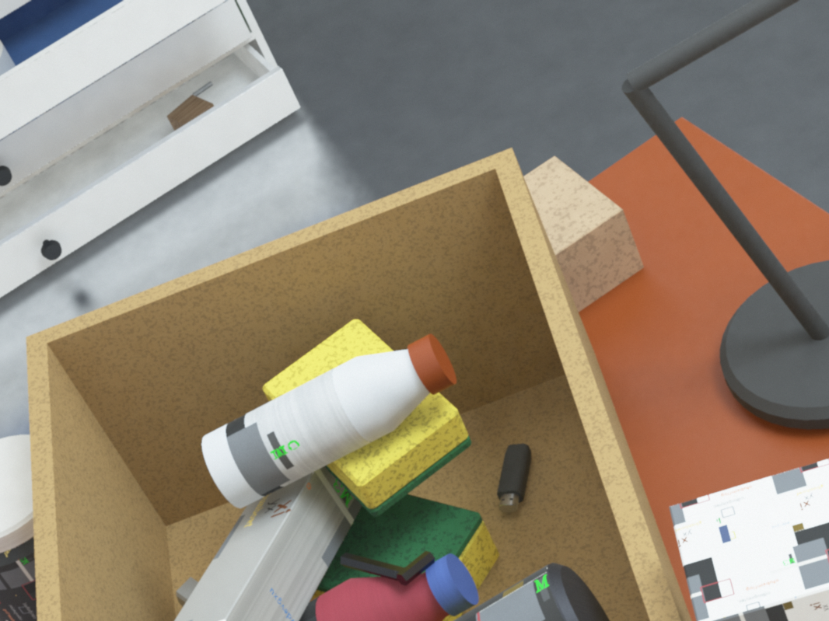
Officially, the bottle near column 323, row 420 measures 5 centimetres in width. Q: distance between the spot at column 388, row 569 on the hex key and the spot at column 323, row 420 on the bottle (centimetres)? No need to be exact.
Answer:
Straight line: 10 centimetres.
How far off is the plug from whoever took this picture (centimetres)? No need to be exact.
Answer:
140 centimetres.
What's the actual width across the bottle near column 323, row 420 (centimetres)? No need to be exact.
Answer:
5 centimetres
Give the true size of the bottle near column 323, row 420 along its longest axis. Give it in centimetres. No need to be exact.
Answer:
16 centimetres.
